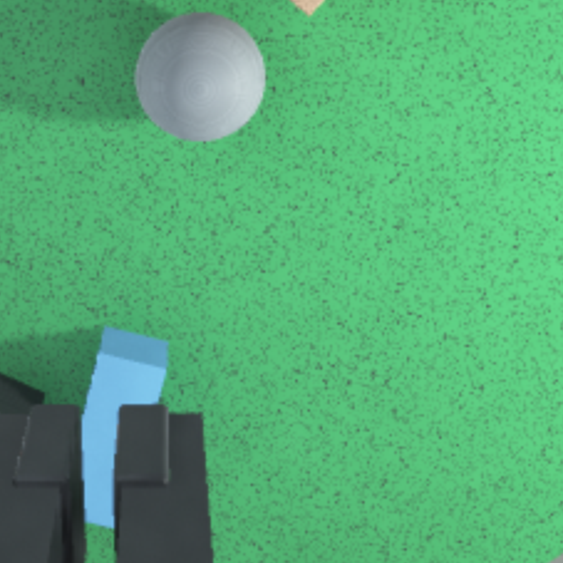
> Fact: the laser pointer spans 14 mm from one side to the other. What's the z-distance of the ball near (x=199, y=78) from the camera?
381 mm
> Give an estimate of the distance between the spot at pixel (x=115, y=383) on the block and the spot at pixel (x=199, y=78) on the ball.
160 mm
